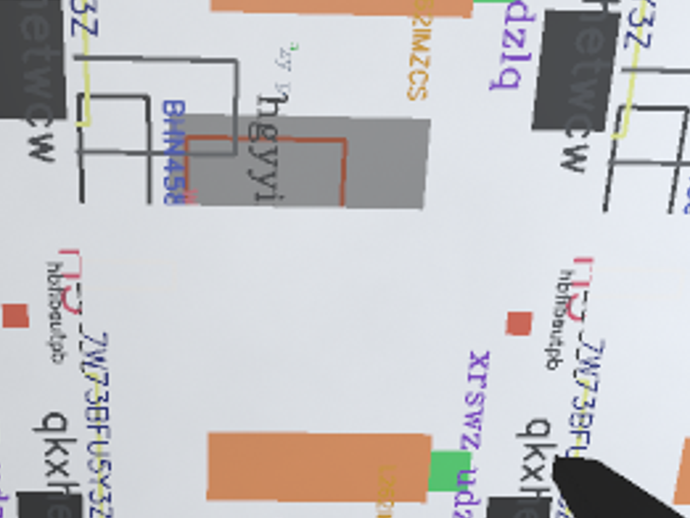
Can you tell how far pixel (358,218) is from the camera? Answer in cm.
25 cm

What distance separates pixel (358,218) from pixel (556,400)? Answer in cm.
7 cm

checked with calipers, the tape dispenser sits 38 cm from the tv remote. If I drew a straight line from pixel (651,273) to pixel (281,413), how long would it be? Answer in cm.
10 cm

